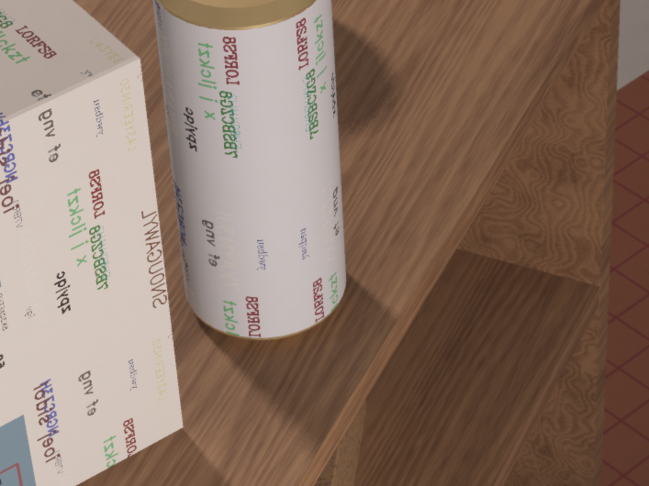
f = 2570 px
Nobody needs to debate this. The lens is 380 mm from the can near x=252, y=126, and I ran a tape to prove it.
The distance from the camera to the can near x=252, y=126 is 380 mm.
